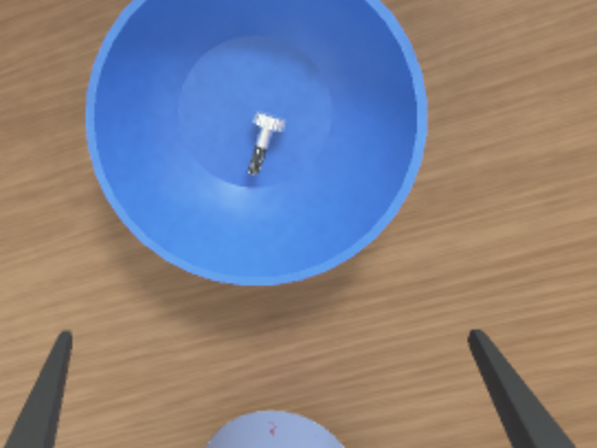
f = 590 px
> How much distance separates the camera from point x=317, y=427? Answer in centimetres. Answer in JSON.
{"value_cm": 25.8}
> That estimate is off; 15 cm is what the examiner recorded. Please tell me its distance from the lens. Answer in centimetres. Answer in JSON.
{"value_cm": 15}
